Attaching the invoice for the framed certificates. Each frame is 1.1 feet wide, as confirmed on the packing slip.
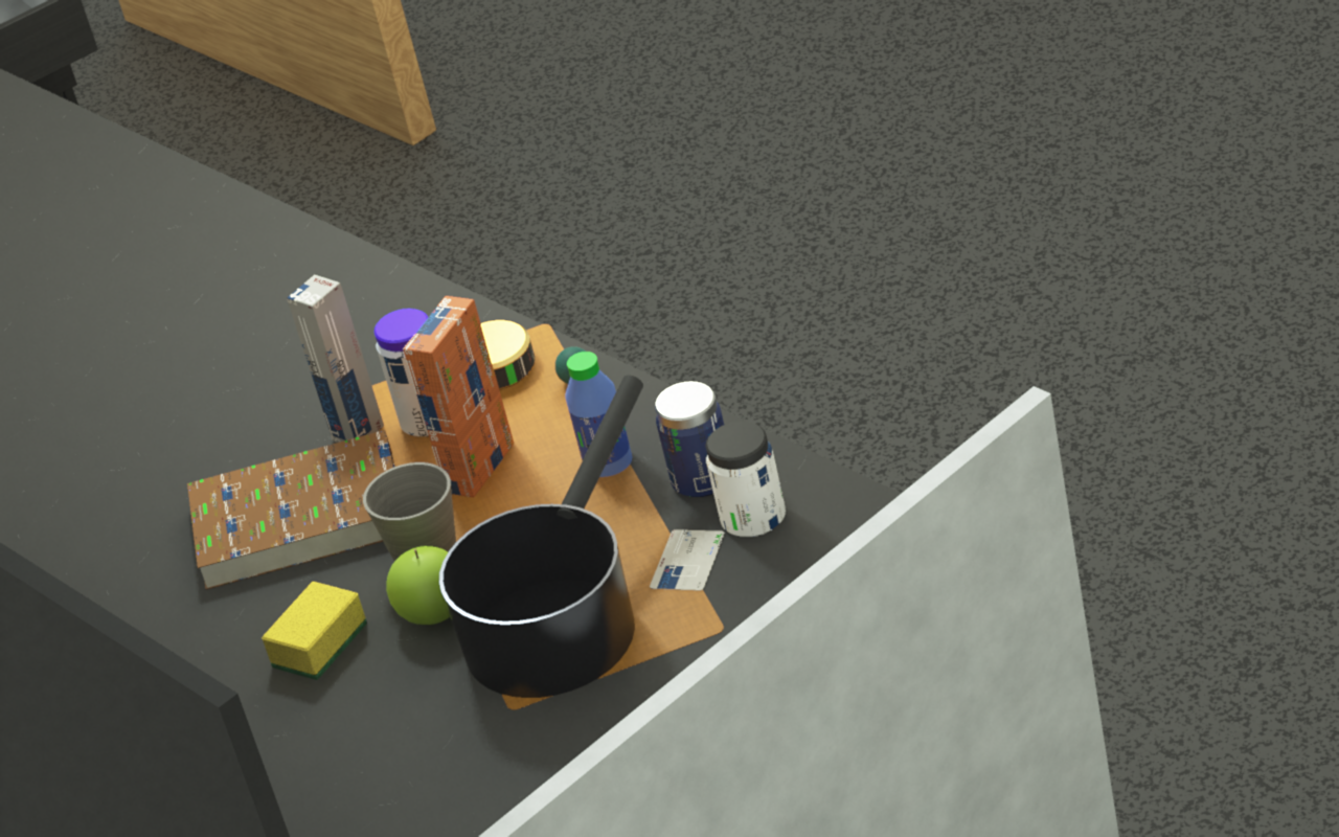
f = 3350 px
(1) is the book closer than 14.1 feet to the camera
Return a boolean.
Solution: True
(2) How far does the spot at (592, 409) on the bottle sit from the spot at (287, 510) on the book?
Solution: I'd say 1.1 feet.
